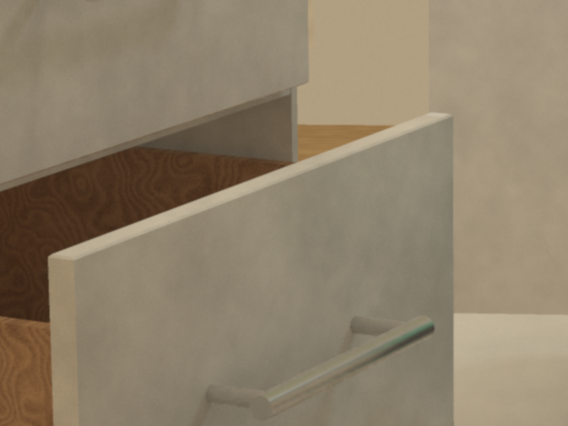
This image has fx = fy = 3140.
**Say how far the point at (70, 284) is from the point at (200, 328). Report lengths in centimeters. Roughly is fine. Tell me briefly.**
Approximately 10cm.

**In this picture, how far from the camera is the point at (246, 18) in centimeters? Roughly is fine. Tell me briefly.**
It's about 146cm away.

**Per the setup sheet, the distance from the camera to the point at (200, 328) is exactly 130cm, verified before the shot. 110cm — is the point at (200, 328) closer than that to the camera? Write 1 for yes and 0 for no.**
0

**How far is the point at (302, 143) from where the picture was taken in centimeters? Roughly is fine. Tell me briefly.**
585cm.

